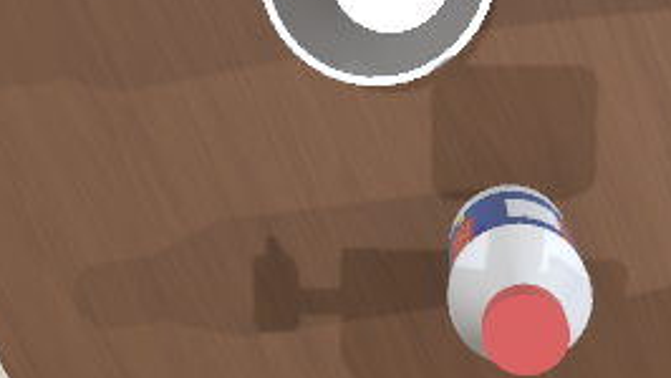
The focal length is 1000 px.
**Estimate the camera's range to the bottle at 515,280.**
364 mm or so.

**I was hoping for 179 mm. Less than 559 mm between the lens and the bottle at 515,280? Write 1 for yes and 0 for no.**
1

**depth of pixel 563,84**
Close to 465 mm.

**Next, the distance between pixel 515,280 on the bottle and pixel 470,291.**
The distance is about 20 mm.

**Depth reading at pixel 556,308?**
Looks like 346 mm.

